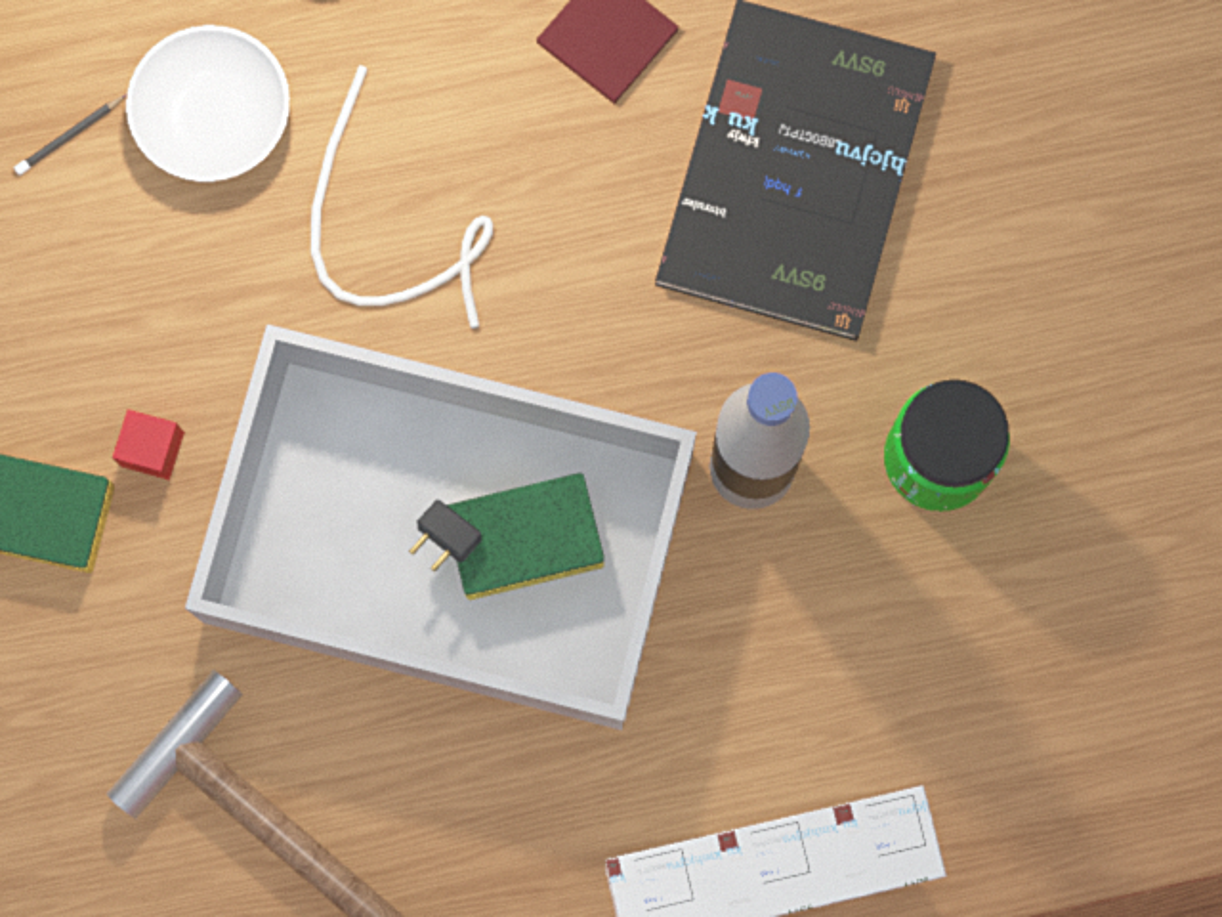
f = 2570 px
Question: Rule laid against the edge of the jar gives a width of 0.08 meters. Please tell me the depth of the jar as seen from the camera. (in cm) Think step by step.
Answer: True span ≈ 8.0 cm (from the question)
Edge pixels: (900, 414), (993, 476)
Span in the image = √((993 - 900)² + (476 - 414)²) = 112 px
Depth = focal length × true span / span in the image = 2570 × 8.0 / 112 = 183.6 cm
